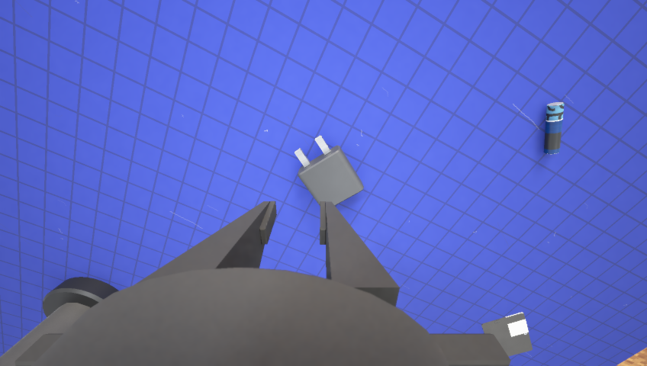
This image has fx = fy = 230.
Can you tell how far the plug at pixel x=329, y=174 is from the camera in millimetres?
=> 206
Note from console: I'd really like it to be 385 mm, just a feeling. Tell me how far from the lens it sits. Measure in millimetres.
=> 206
